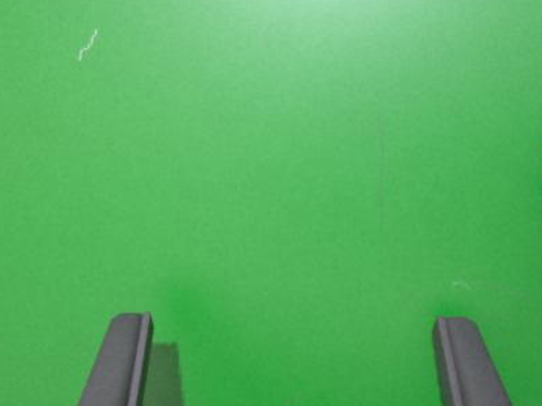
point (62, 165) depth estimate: 145 millimetres
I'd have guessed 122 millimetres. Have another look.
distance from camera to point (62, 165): 145 millimetres
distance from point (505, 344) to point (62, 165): 103 millimetres
